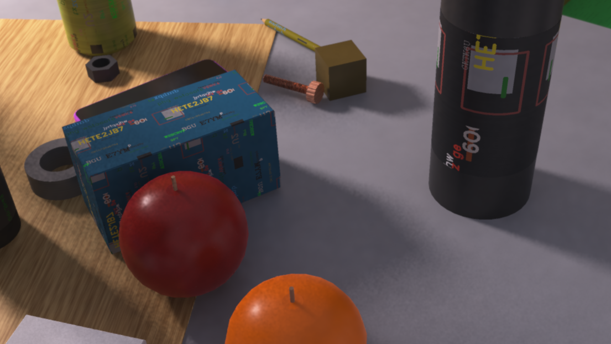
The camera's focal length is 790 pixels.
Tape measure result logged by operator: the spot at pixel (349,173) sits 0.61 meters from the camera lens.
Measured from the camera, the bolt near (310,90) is 0.674 meters away.
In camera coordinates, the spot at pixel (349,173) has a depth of 0.61 meters.
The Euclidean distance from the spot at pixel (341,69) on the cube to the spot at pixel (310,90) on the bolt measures 0.032 meters.
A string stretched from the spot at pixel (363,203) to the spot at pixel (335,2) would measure 0.317 meters.
